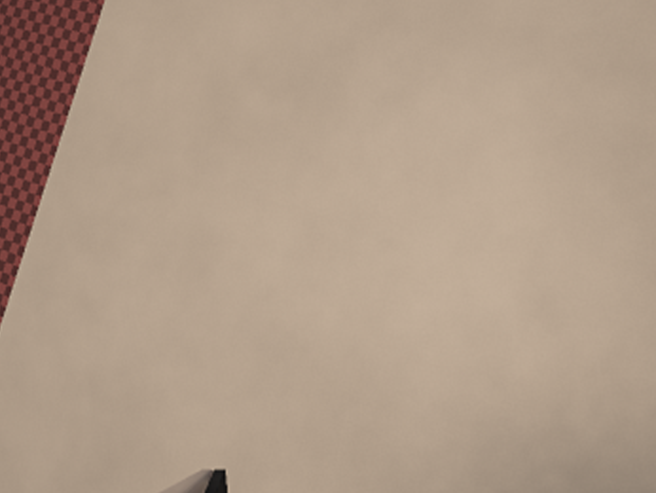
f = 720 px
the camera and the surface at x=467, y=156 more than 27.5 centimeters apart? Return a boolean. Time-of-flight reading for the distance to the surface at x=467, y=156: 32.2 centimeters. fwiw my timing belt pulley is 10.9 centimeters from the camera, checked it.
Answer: True
